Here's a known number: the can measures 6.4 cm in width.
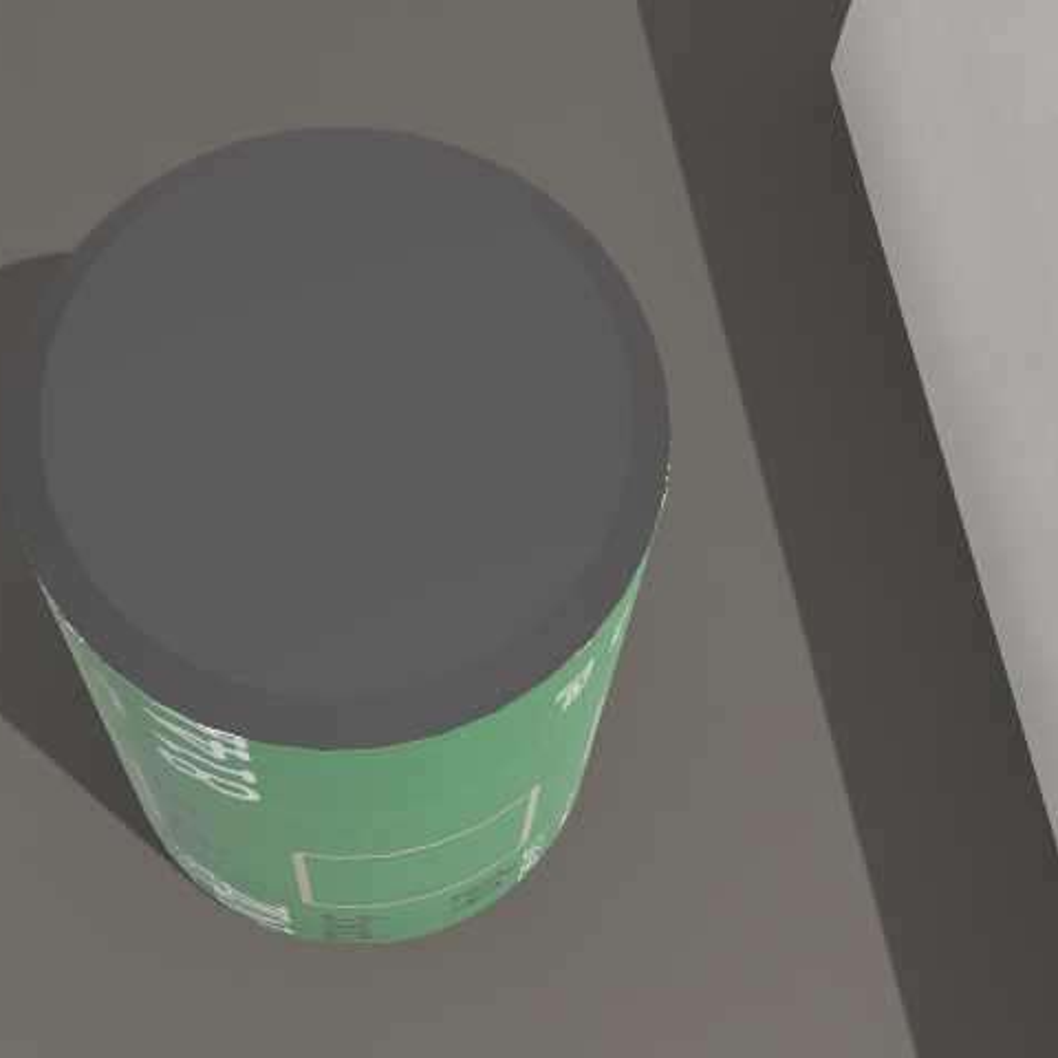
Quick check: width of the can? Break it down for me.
True size ≈ 6.4 cm (as stated)
There's nothing to calculate: the width is 6.4 cm.
